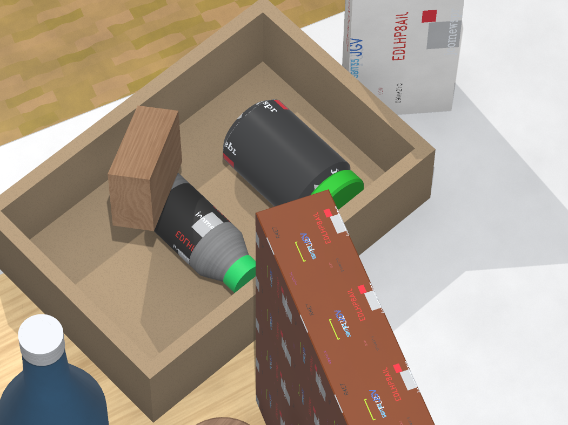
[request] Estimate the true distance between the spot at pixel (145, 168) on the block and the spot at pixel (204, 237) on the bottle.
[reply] 8 cm
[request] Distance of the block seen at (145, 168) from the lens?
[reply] 203 cm
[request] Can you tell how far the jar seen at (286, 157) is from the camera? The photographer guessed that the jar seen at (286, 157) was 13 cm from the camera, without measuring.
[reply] 210 cm
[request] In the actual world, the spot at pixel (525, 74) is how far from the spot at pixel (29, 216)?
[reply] 44 cm
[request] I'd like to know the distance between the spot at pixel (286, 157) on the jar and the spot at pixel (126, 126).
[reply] 13 cm
